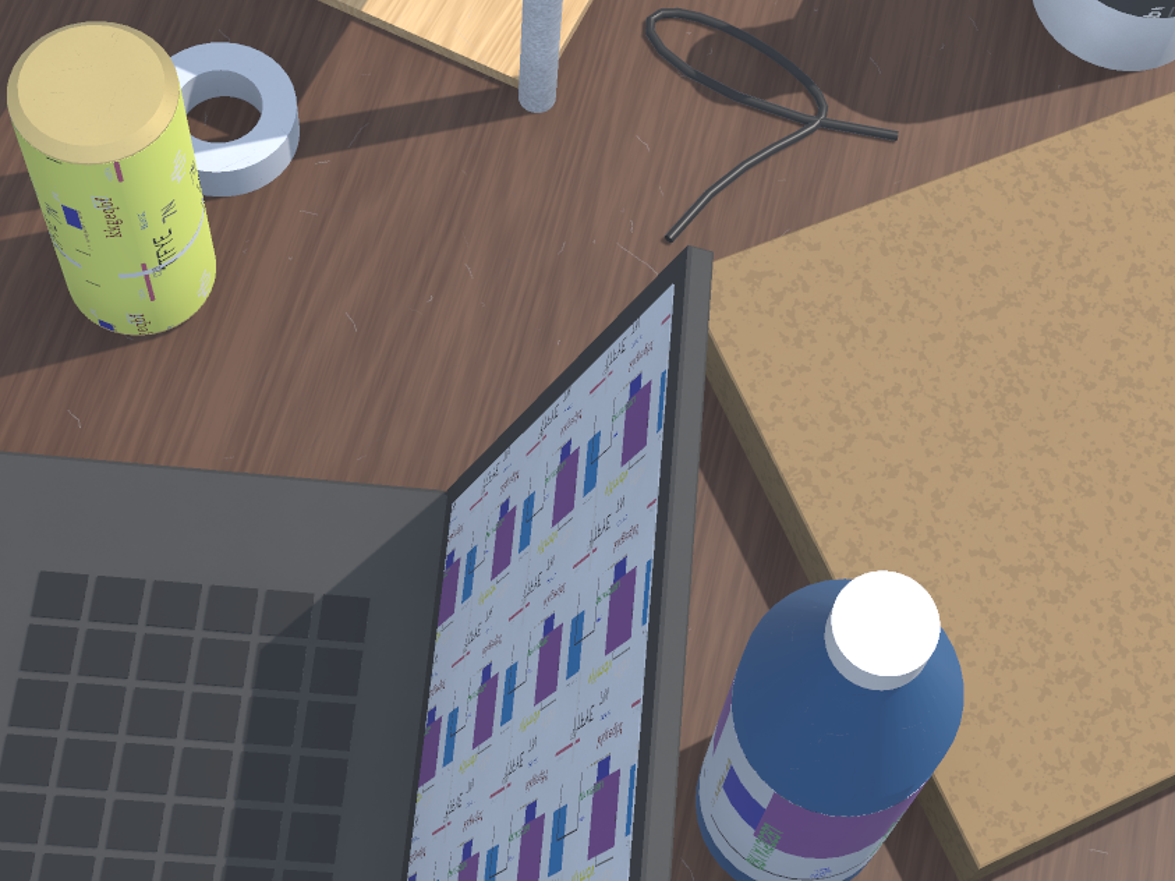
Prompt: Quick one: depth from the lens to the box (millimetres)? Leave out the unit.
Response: 834

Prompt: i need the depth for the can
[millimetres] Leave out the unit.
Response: 726

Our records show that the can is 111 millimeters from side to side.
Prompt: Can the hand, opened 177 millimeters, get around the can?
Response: Yes

